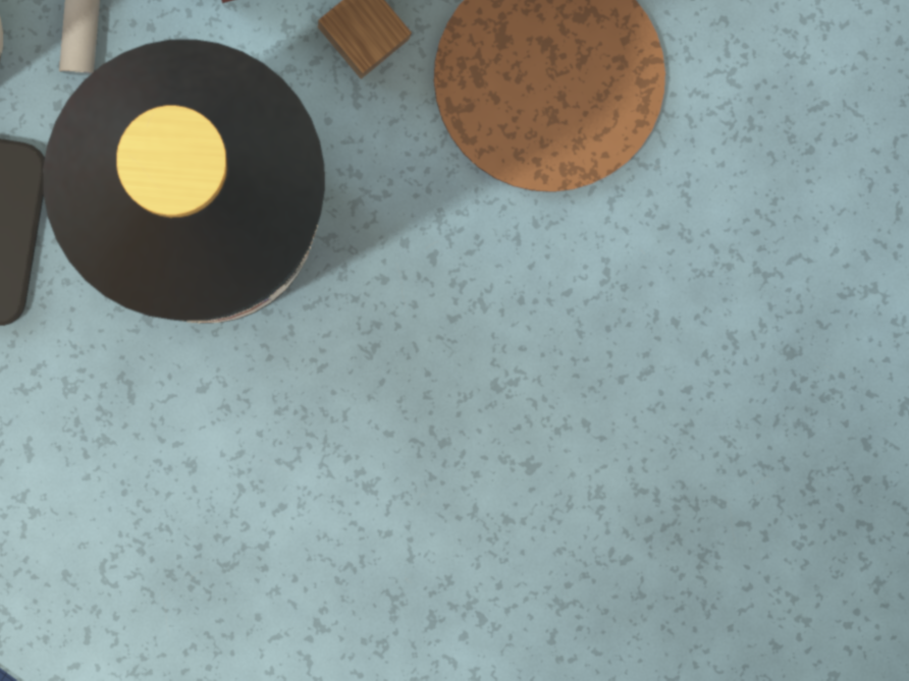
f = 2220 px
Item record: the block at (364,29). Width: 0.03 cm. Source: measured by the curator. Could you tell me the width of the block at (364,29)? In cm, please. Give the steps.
0.03 cm can't be right, so I'll go by the picture.
Depth ~ 90.4 cm
Edges: (337, 51), (390, 7)
Apparent span = sqrt((390 - 337)**2 + (51 - 7)**2) = 69 px
True span = depth * apparent span / focal length = 90.4 * 69 / 2220 = 2.8 cm
